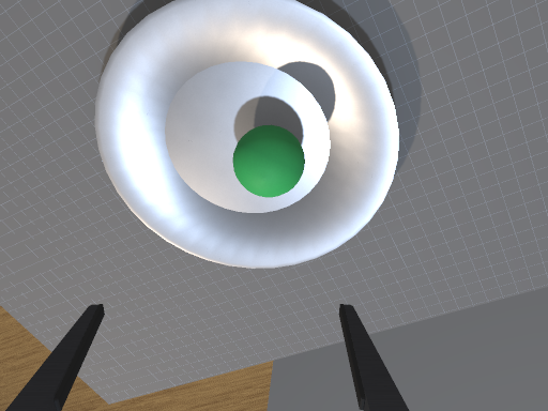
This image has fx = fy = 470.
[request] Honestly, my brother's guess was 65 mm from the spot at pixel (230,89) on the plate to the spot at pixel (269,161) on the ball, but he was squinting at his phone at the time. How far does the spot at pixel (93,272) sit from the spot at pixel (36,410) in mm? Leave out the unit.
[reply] 282
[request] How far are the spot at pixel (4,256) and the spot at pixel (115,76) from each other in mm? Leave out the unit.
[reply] 205
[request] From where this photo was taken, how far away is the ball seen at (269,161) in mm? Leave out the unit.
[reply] 261
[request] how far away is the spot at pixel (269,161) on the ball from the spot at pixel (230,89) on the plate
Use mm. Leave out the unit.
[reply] 55
